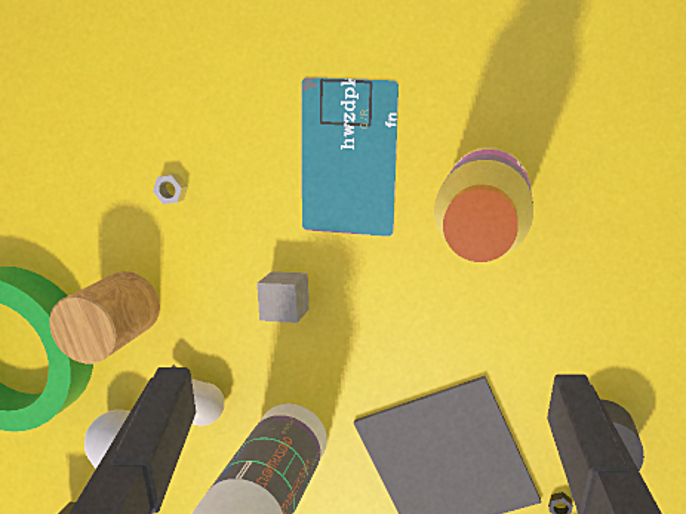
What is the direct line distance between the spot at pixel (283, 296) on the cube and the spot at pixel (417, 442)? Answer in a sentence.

Between the spot at pixel (283, 296) on the cube and the spot at pixel (417, 442), the distance is 123 mm.

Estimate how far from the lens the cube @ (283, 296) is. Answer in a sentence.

The distance from the camera to the cube @ (283, 296) is 374 mm.

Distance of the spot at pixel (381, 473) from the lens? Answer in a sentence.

The distance between the lens and the spot at pixel (381, 473) is 410 mm.

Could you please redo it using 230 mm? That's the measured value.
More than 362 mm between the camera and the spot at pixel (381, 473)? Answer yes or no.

No

